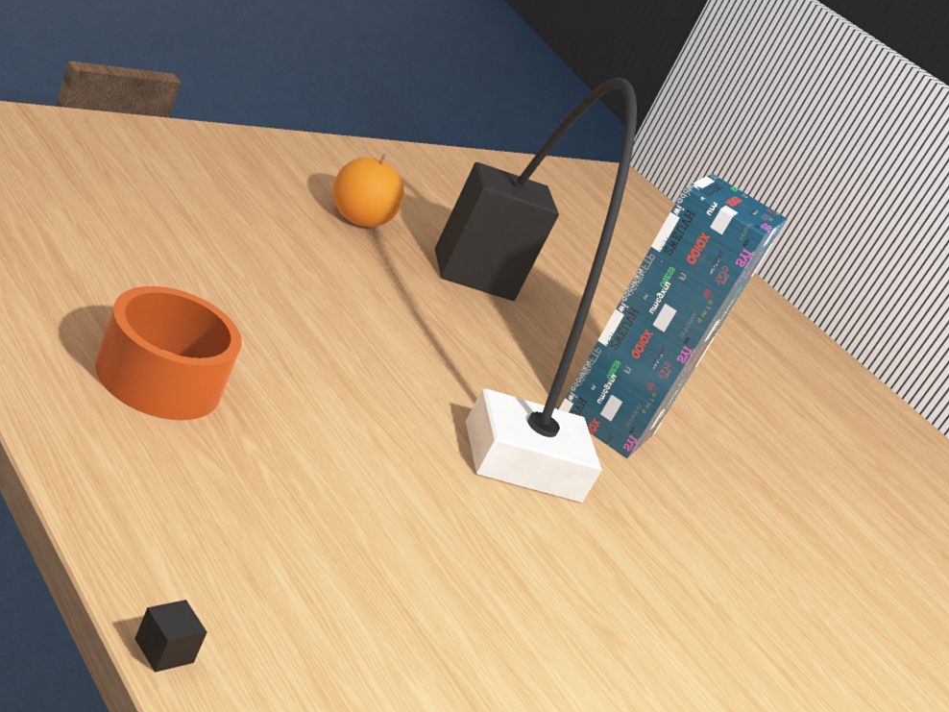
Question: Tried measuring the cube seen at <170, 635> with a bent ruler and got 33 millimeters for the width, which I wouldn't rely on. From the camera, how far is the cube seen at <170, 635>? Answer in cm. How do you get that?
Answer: Actual size ≈ 3.5 cm
Edge pixels: (142, 652), (198, 618)
Size in pixels = √((198 - 142)² + (652 - 618)²) = 66 px
Focal length ≈ 1340 px
Depth = focal length · actual size / size in pixels = 1340 · 3.5 / 66 = 71.1 cm
